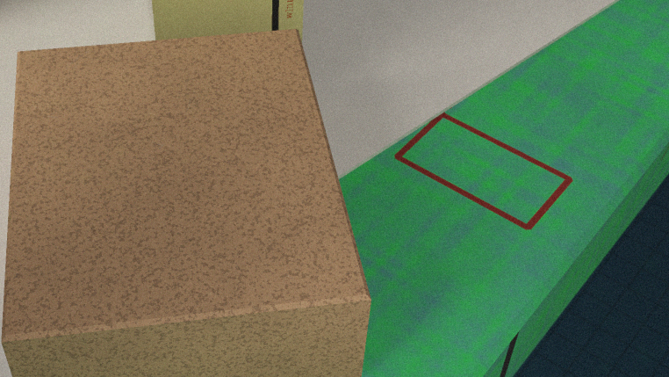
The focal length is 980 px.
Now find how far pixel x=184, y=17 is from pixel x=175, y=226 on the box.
70 mm

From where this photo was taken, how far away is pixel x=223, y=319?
176 mm

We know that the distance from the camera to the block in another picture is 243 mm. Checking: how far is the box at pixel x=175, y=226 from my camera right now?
189 mm

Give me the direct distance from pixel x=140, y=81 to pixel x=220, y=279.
60 mm

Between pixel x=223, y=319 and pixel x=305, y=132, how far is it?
51 mm

